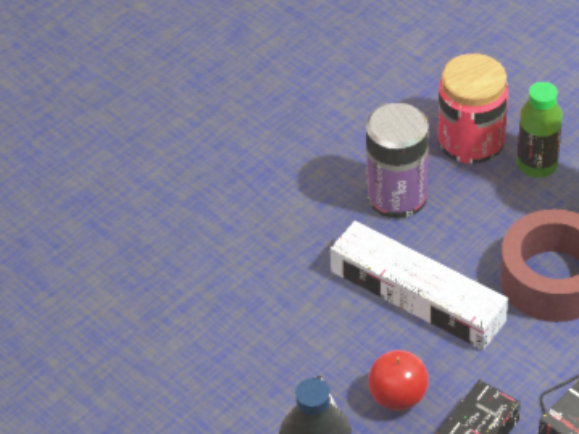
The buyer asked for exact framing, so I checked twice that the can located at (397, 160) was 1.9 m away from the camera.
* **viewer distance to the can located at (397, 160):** 1.9 m
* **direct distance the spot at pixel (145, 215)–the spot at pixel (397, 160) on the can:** 0.3 m
